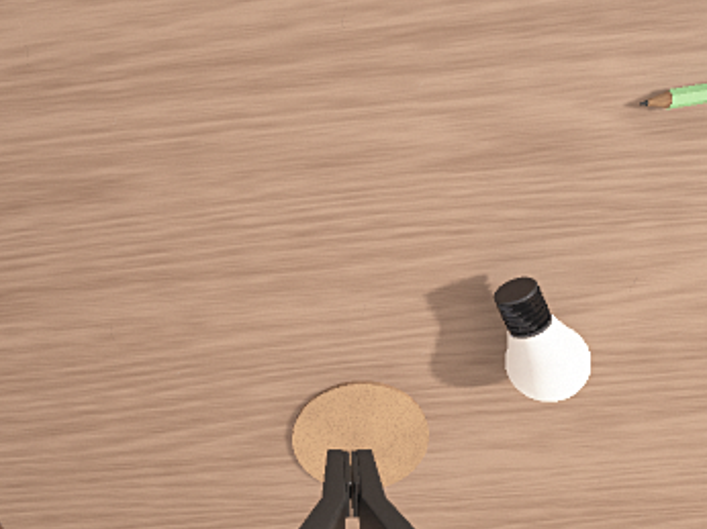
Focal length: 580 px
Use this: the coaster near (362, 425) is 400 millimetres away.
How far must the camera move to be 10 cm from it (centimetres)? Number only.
30
